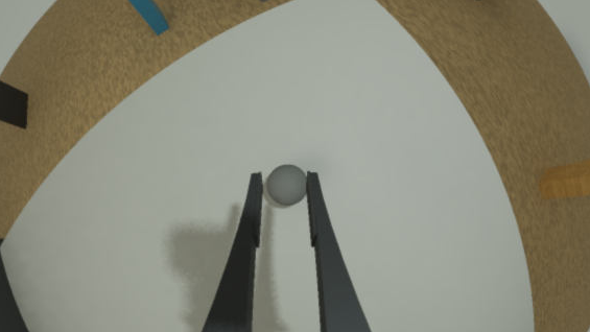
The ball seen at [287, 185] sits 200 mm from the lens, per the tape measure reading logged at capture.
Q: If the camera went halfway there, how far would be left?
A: 100 mm
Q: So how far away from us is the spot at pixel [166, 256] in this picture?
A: about 229 mm
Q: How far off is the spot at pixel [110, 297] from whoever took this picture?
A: about 219 mm
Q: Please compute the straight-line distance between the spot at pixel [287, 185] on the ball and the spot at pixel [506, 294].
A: about 371 mm
